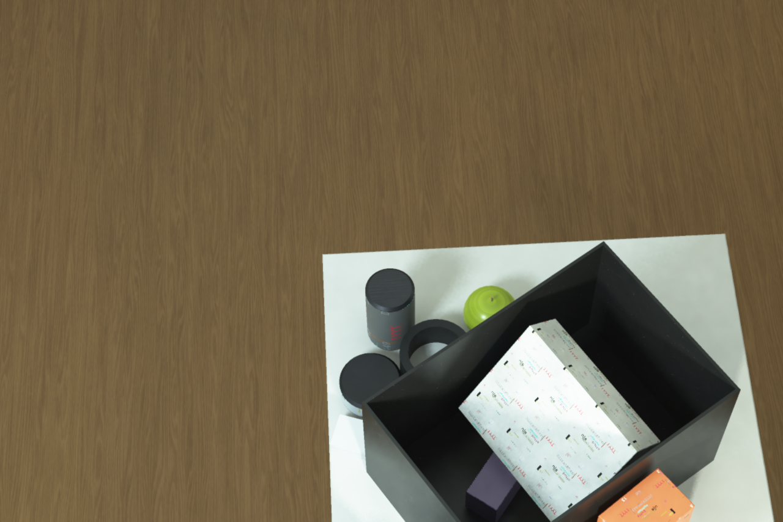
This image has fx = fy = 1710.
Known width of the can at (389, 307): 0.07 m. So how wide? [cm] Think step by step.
Actual span = 7.0 cm (from the question)
No estimate is needed, so the answer is 7.0 cm.
